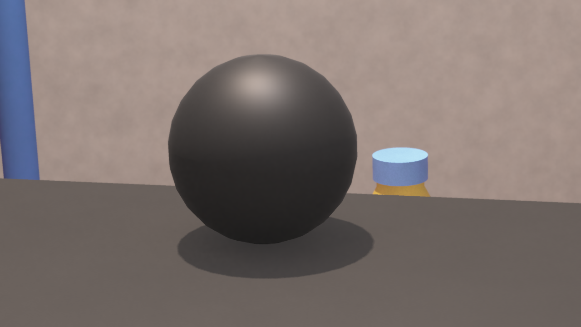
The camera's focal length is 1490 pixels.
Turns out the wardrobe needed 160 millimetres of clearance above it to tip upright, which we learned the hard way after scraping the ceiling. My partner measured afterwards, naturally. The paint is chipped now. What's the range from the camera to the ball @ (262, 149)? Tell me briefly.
Depth: 491 millimetres.

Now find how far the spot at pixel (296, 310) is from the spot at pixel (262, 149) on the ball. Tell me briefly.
Just about 57 millimetres.

